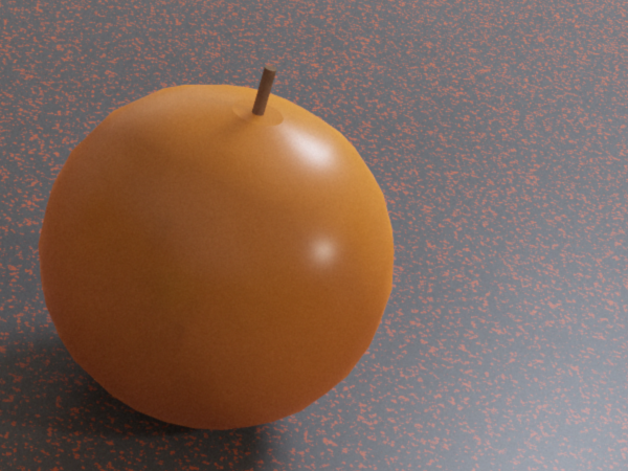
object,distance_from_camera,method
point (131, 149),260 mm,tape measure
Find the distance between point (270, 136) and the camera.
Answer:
That's 263 mm.
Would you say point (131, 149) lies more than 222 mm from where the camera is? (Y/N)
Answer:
Y.
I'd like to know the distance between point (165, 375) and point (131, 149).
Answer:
Straight line: 36 mm.
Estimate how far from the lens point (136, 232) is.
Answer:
Depth: 253 mm.
